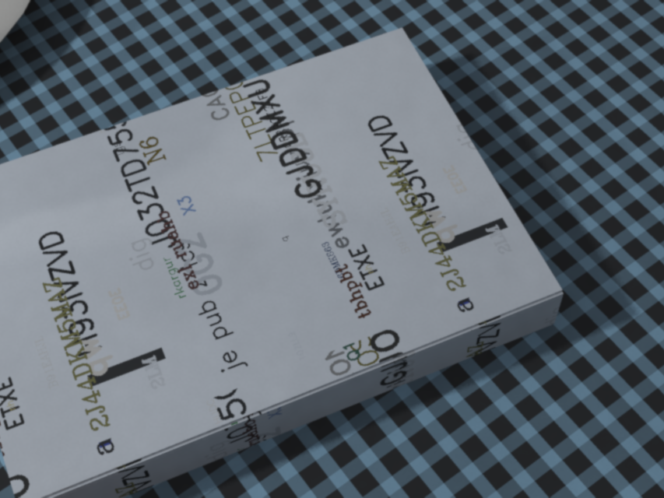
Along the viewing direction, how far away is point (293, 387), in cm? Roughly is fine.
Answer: 37 centimeters.
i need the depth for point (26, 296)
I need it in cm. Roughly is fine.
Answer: 39 centimeters.
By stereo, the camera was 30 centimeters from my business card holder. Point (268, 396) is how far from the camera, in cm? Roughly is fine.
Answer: 37 centimeters.
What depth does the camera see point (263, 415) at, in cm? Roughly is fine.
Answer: 37 centimeters.
